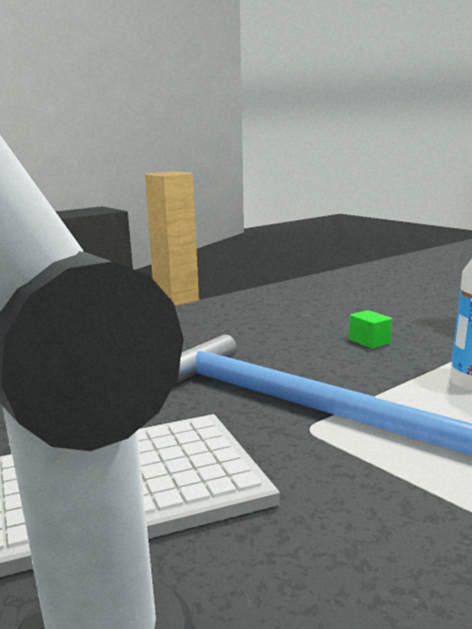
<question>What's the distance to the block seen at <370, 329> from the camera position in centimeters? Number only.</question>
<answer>70</answer>
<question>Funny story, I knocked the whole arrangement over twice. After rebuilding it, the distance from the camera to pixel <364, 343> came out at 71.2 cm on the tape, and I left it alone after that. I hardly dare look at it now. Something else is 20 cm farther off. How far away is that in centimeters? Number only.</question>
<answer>91.2</answer>
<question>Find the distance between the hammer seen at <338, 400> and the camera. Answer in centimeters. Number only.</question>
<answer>52.3</answer>
